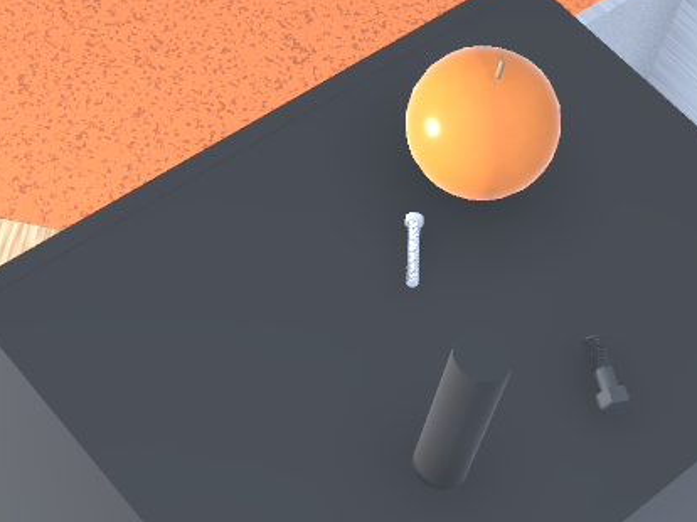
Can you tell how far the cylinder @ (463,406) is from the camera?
561 mm
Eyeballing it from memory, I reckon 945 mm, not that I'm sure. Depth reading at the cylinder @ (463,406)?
561 mm
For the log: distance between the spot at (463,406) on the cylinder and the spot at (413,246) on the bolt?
125 mm
